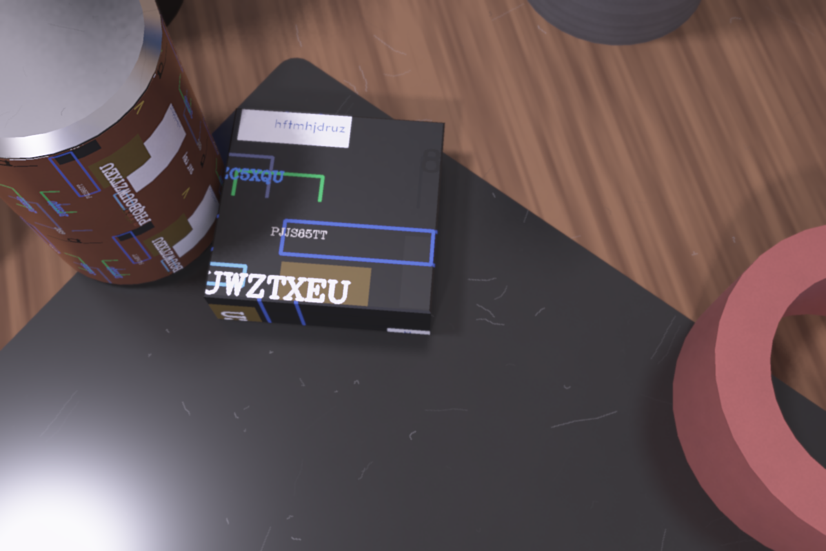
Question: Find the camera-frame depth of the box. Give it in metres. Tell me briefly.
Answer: I'd say 0.319 meters.

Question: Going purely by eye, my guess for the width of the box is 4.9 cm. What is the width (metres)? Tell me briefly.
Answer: 0.081 meters, roughly.

